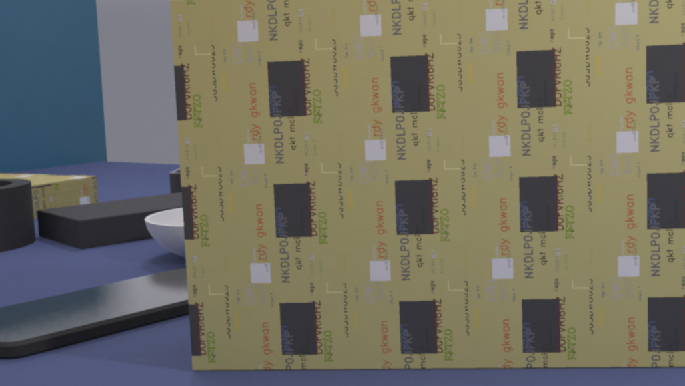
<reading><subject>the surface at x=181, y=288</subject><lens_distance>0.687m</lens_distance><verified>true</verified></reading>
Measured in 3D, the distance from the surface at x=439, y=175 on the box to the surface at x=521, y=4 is 0.096m.
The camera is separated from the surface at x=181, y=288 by 0.687m.
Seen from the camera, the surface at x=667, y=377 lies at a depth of 0.484m.
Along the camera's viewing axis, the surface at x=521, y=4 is 0.483m out.
